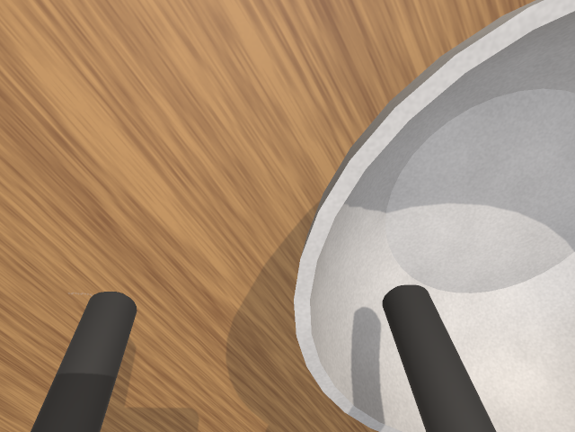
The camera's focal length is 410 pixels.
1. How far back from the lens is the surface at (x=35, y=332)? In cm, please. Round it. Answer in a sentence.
The depth of the surface at (x=35, y=332) is 12 cm.
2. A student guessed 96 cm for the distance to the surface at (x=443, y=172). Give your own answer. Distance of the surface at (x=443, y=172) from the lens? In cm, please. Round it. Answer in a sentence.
Seen from the camera, the surface at (x=443, y=172) lies at a depth of 10 cm.
